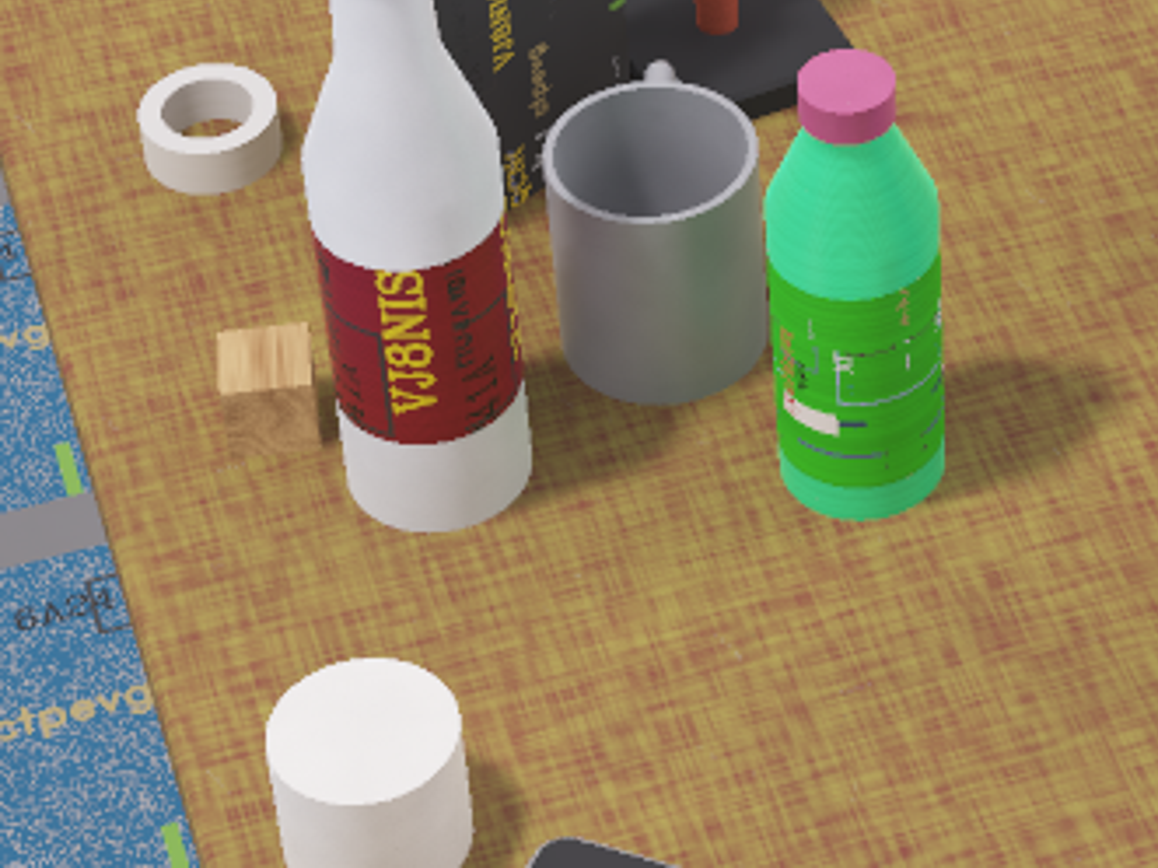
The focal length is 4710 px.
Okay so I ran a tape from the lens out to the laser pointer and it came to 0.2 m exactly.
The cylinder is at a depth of 1.37 m.
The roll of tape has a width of 0.05 m.
